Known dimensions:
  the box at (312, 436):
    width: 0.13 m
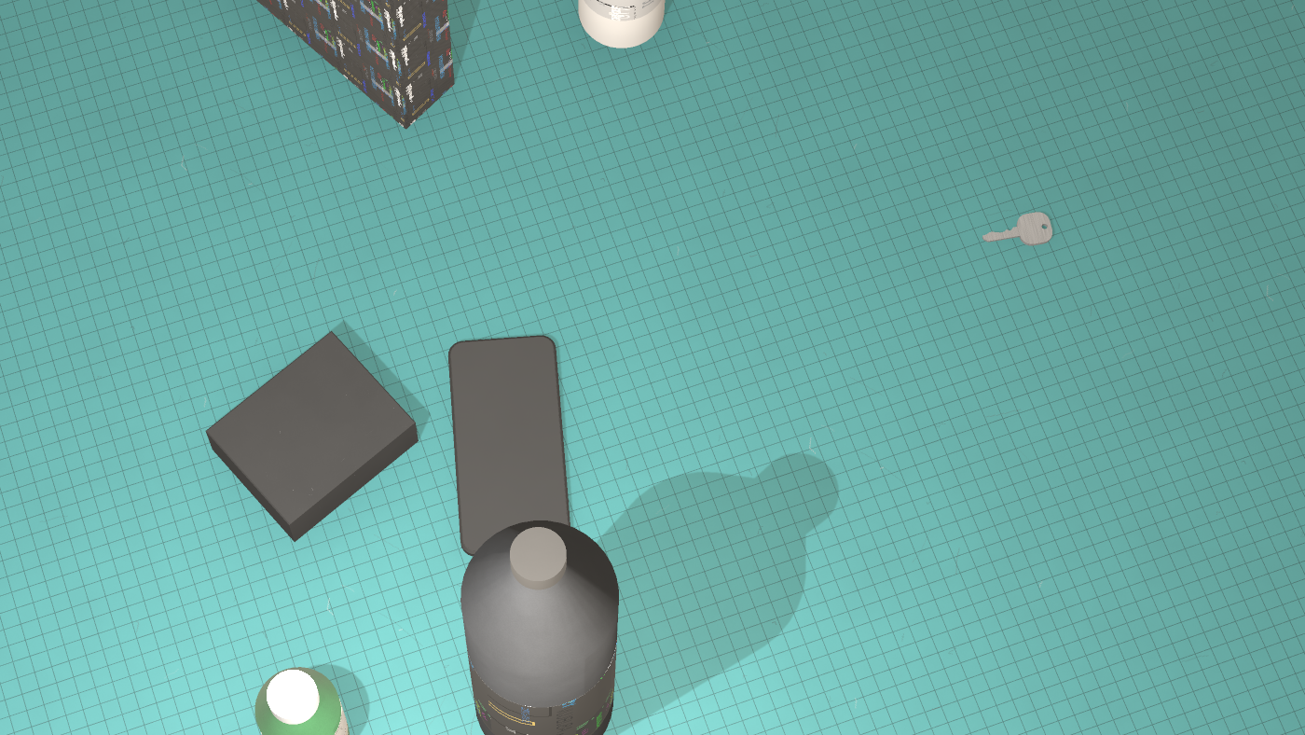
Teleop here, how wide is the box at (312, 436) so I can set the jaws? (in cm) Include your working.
Physical span = 13.0 cm (as stated)
So the width is 13.0 cm.
